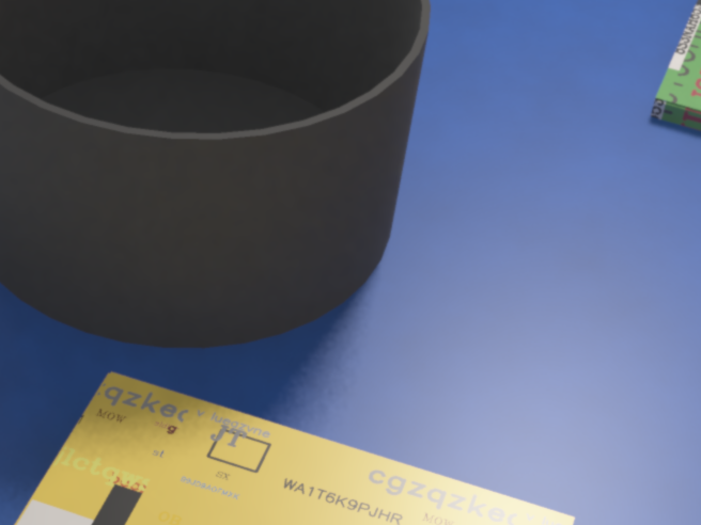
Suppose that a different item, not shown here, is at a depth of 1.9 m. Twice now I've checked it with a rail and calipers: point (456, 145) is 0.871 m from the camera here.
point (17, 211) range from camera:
0.724 m
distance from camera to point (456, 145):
0.871 m
